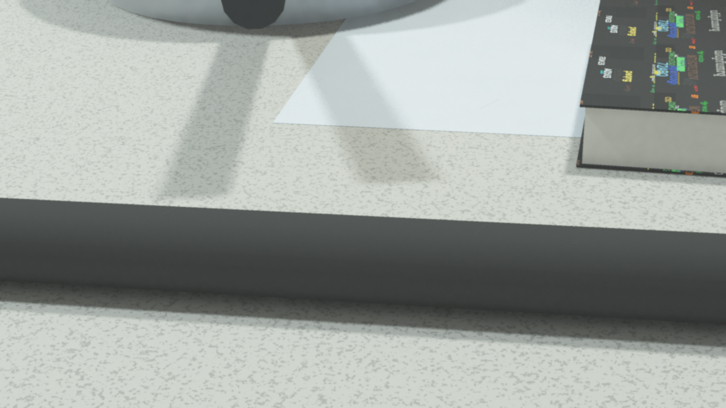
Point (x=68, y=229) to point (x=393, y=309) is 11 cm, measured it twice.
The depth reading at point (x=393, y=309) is 40 cm.
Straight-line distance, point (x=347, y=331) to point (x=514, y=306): 5 cm.
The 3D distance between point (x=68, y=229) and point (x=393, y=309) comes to 11 cm.
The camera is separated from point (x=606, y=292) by 37 cm.
